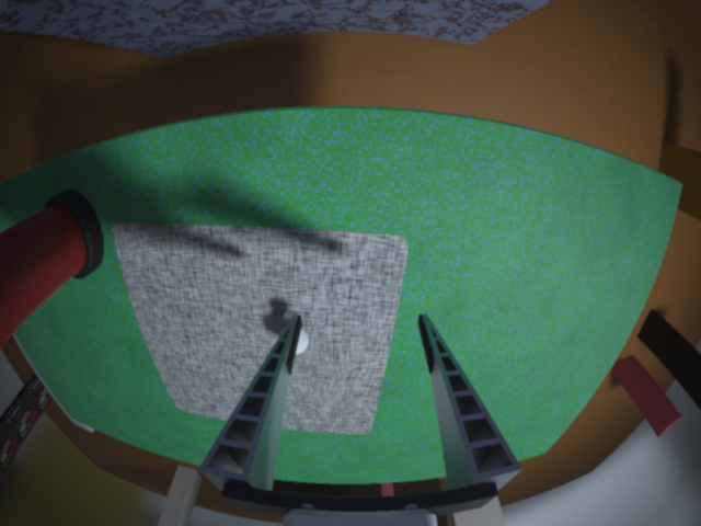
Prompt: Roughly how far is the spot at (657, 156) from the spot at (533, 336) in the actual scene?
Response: About 166.6 cm apart.

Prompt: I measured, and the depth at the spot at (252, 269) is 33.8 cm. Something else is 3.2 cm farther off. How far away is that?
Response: Going by the figure you gave, it's 37 cm.

